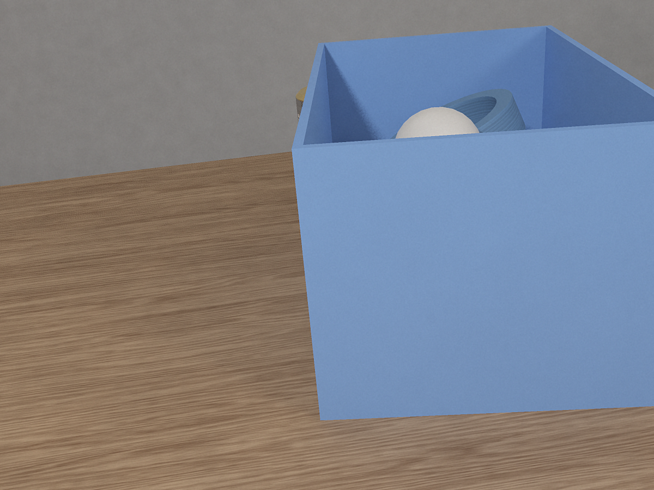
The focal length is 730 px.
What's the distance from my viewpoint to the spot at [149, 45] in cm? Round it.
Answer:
276 centimeters.
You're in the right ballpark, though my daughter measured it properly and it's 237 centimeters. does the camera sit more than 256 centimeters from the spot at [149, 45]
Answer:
No.
